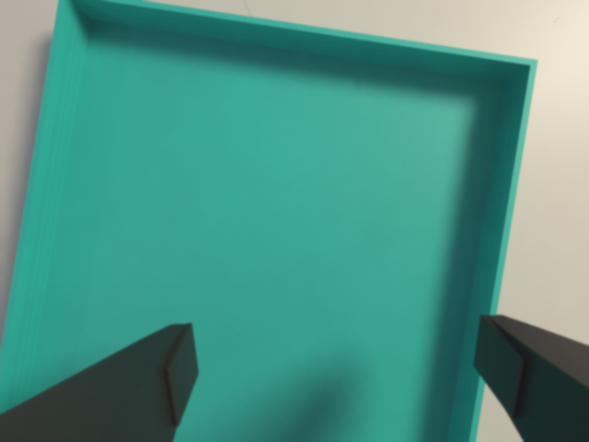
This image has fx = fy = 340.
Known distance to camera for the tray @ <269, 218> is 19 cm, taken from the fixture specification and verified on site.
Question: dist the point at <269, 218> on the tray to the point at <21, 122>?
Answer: 15 cm.

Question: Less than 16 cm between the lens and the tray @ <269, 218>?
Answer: No.

